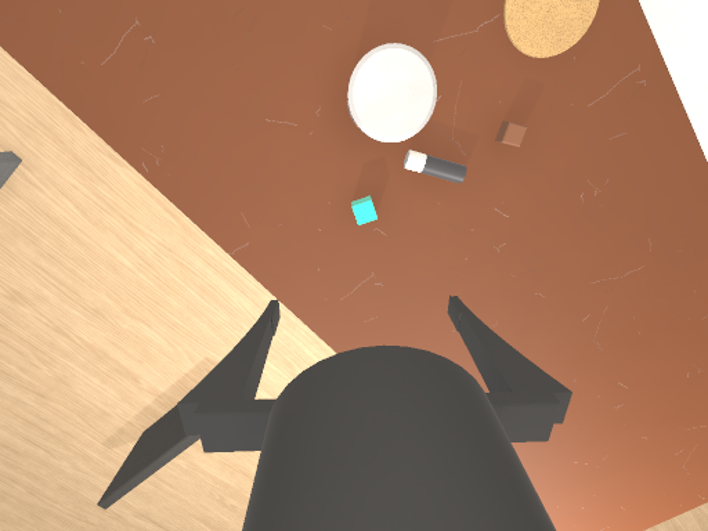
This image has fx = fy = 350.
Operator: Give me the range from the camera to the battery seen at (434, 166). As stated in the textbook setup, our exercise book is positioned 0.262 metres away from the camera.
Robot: 0.395 metres
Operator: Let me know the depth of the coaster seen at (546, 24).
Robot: 0.357 metres
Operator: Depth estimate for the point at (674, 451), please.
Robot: 0.621 metres
